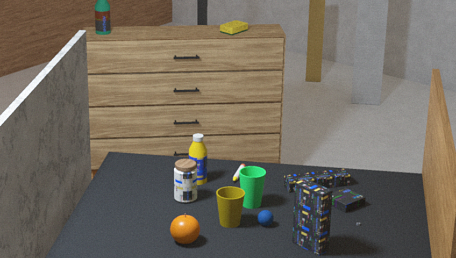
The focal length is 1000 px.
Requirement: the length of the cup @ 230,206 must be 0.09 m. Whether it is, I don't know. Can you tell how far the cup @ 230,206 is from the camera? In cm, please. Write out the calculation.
Actual size ~ 11.2 cm
Edges: (230, 186), (230, 227)
Apparent size = 227 - 186 = 41 px
Distance = focal length * actual size / apparent size = 1000 * 11.2 / 41 = 273.2 cm
